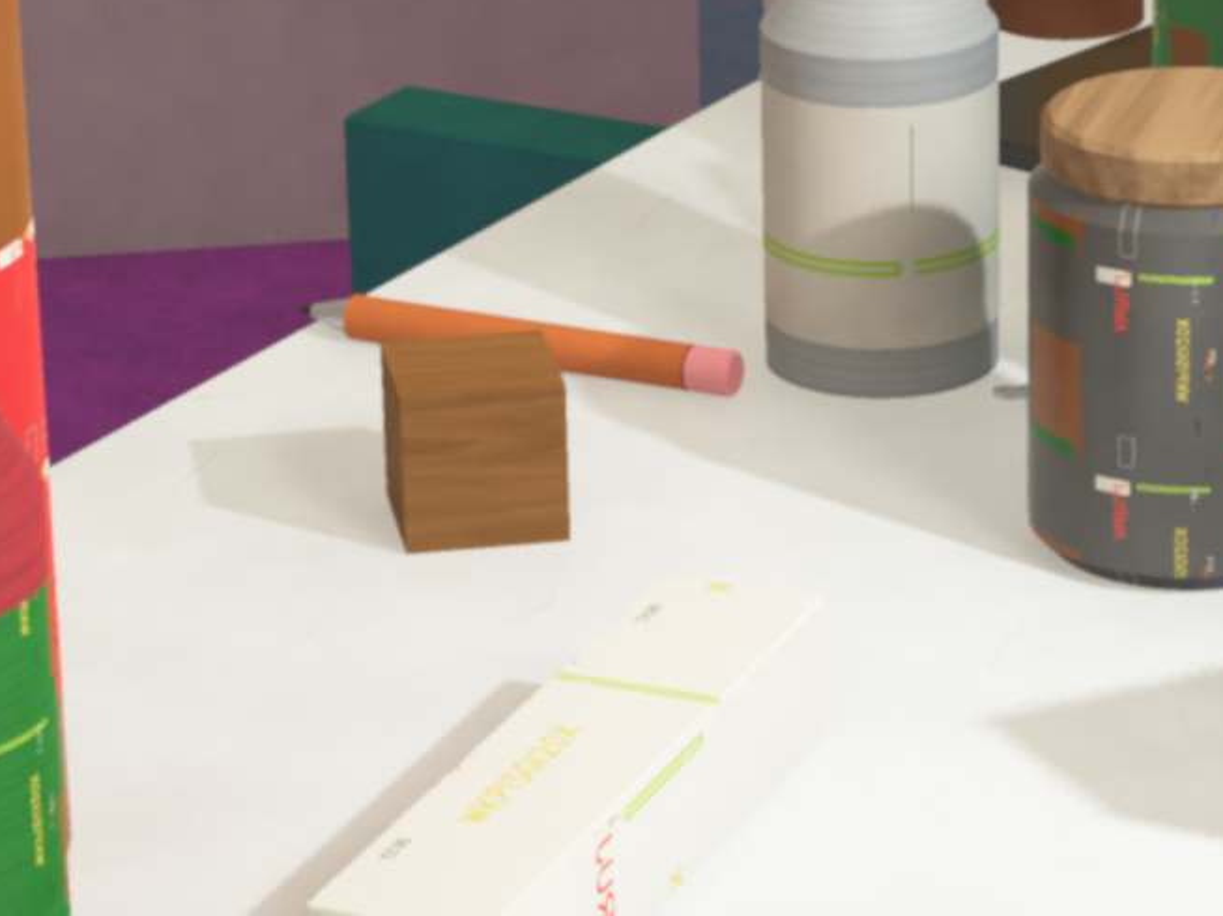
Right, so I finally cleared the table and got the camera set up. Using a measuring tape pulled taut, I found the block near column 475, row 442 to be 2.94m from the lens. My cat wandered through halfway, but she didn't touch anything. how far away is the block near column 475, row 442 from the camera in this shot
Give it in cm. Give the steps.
Distance: about 294.0 cm (given)
No estimate is needed, so the answer is 294.0 cm.
